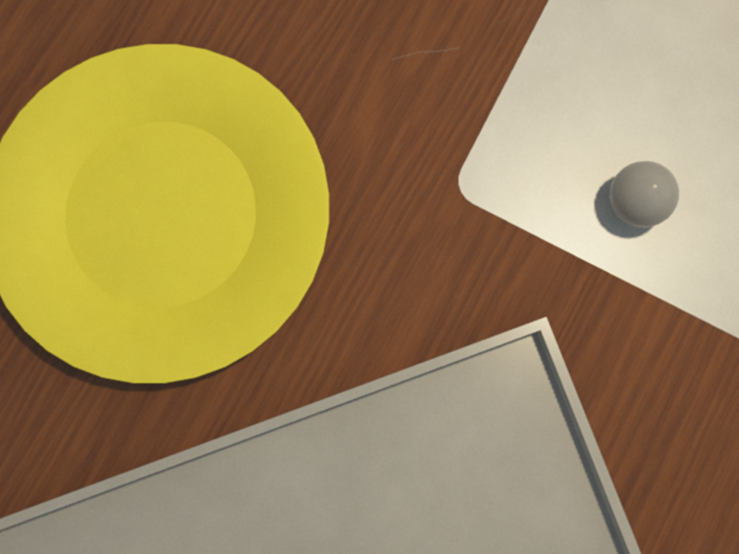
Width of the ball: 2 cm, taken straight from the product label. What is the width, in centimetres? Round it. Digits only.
2

